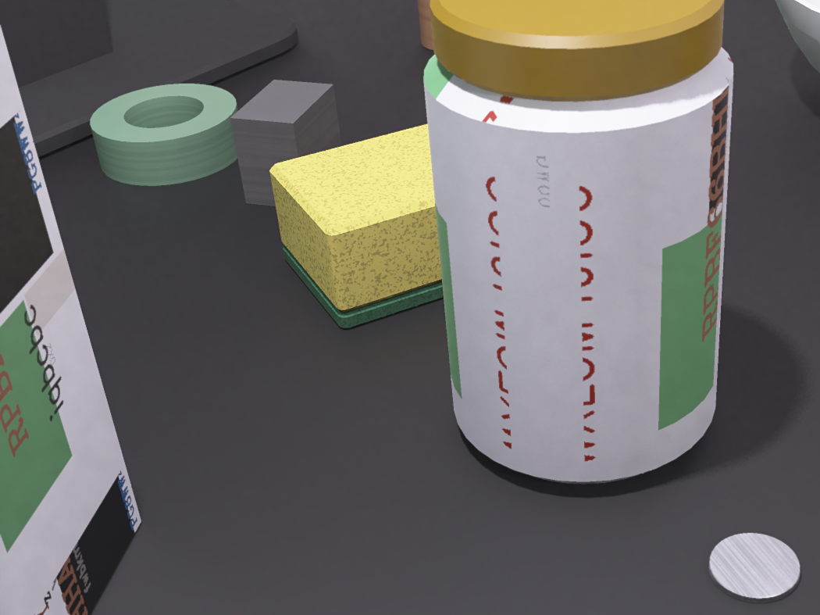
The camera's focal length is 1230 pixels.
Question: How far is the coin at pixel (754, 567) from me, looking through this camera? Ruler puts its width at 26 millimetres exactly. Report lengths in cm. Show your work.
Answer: Actual size = 2.6 cm (as stated)
Edge pixels: (709, 568), (800, 568)
Size in pixels = 800 - 709 = 91 px
Depth = focal length · actual size / size in pixels = 1230 · 2.6 / 91 = 35.1 cm
